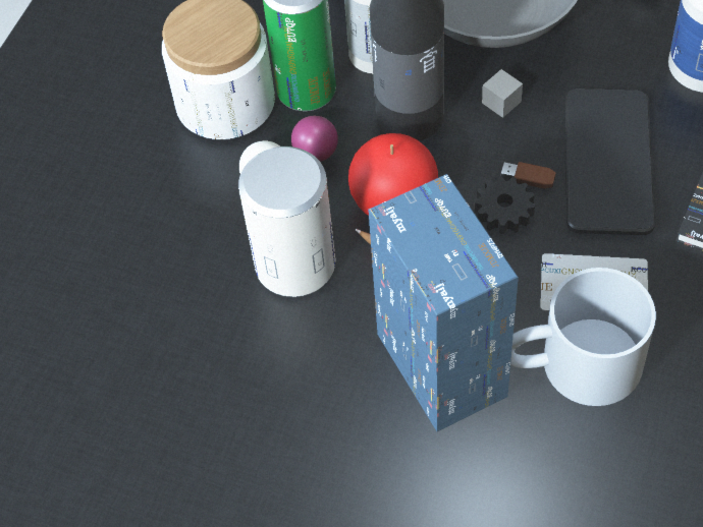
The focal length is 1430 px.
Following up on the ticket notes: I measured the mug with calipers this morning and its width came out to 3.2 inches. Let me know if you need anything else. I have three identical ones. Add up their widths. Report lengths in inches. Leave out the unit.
9.6
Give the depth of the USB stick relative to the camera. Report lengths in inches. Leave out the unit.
48
